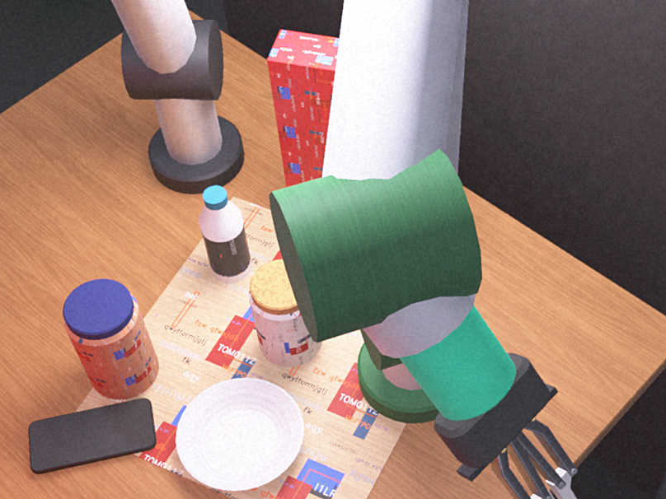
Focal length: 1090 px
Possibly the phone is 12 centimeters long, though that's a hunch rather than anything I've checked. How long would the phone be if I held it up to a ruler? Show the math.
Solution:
Depth ~ 133.4 cm
Endpoints: (30, 449), (153, 422)
Span in pixels = sqrt((153 - 30)**2 + (449 - 422)**2) = 126 px
Real span = depth * span in pixels / focal length = 133.4 * 126 / 1090 = 15.4 cm
